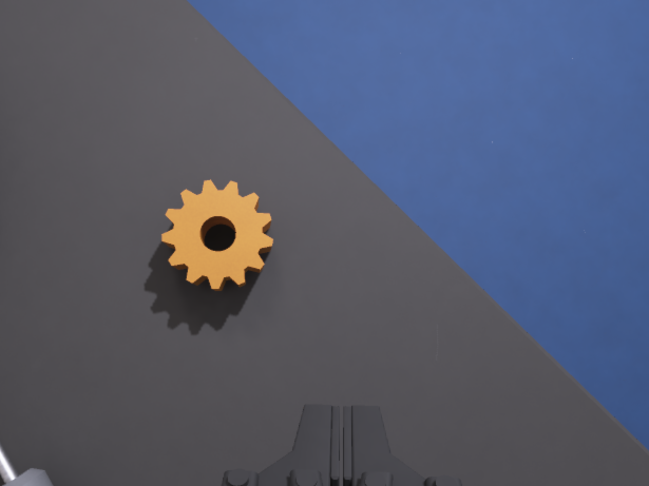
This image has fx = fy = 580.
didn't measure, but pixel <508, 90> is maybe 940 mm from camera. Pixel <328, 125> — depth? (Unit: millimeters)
1015 mm
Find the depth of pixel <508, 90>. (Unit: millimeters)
1064 mm
